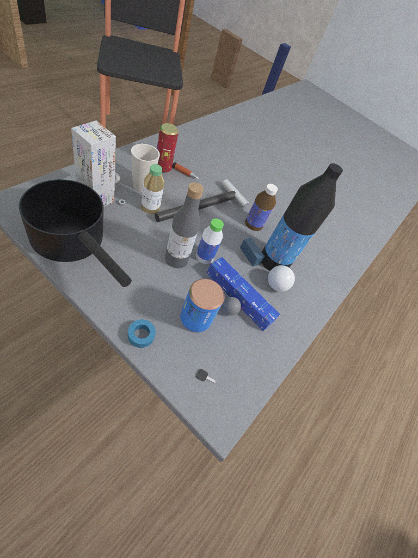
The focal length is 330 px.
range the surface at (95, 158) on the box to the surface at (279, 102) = 107.5cm
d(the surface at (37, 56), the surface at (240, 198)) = 238.8cm
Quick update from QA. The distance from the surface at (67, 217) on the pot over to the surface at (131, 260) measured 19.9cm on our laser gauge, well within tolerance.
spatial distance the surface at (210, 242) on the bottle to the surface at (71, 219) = 35.1cm
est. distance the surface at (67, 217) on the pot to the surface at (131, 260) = 19.9cm
